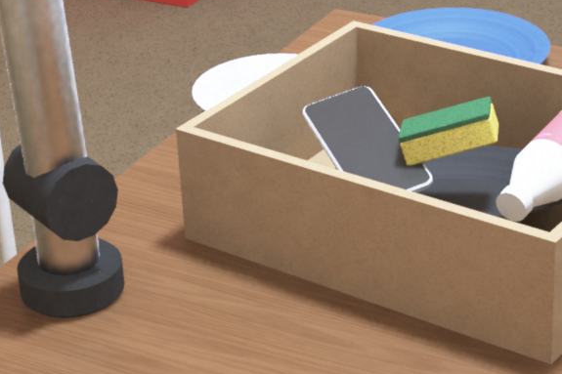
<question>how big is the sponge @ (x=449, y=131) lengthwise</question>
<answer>0.3 ft</answer>
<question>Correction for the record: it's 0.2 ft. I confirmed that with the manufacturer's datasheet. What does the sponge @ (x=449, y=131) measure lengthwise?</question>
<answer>0.2 ft</answer>
